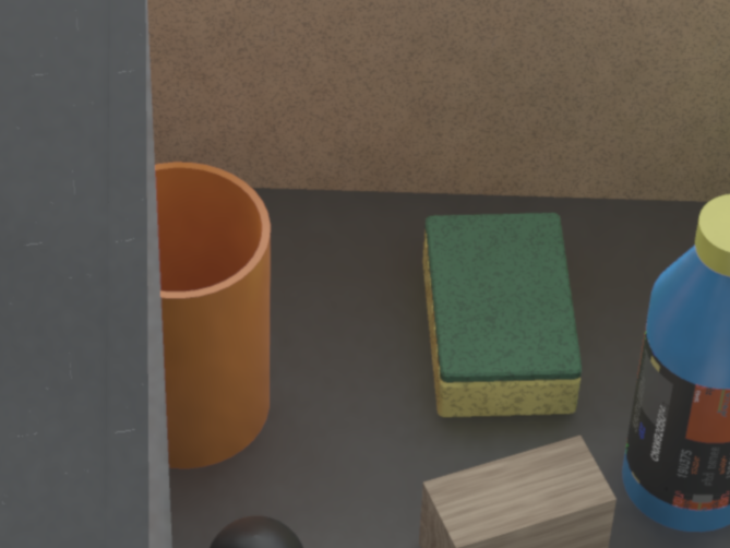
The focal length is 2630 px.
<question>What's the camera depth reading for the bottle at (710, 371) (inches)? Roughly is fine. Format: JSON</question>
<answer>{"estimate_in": 39}</answer>
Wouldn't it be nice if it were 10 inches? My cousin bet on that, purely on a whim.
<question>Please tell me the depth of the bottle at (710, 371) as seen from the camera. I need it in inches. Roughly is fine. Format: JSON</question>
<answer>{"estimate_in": 39}</answer>
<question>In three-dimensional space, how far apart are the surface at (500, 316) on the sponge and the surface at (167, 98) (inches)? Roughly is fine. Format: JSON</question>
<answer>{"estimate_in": 7}</answer>
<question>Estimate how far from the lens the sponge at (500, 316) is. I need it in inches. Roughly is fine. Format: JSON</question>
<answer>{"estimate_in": 44}</answer>
